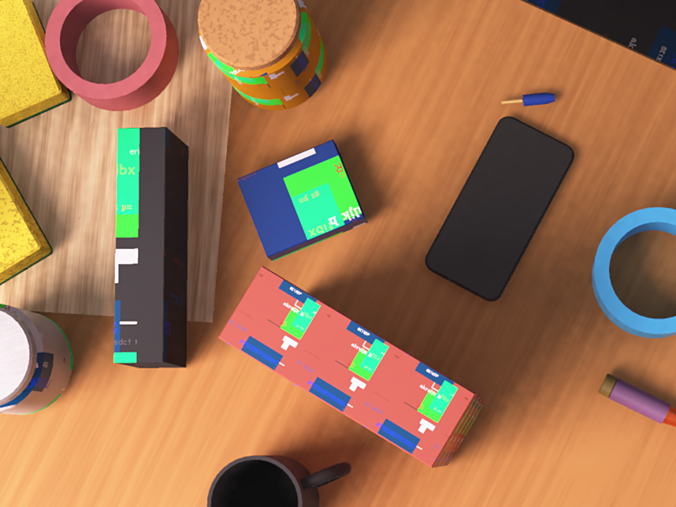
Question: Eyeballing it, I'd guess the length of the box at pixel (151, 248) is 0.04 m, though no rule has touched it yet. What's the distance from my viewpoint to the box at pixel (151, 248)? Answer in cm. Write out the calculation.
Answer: Physical span ~ 18.7 cm
Edges: (150, 367), (153, 127)
Span in pixels = sqrt((153 - 150)**2 + (367 - 127)**2) = 240 px
Focal length ~ 1640 px
Distance = focal length * physical span / span in pixels = 1640 * 18.7 / 240 = 127.8 cm
